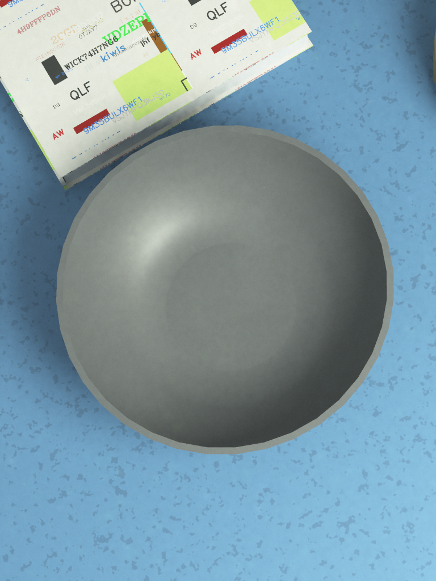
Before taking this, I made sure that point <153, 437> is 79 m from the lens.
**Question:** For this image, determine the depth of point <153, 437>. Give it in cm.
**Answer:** Roughly 79cm. The 79 m figure must have the wrong number or unit.

